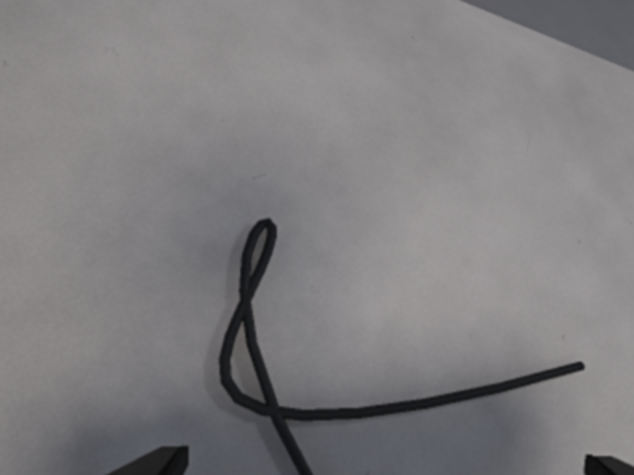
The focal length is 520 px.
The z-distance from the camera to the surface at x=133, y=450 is 12.9 centimeters.
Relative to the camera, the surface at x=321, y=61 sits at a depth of 19.1 centimeters.
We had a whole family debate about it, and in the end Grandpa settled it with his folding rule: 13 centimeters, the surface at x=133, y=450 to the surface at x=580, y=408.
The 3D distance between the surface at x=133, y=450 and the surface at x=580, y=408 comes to 13 centimeters.
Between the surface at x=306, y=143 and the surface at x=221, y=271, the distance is 5.2 centimeters.
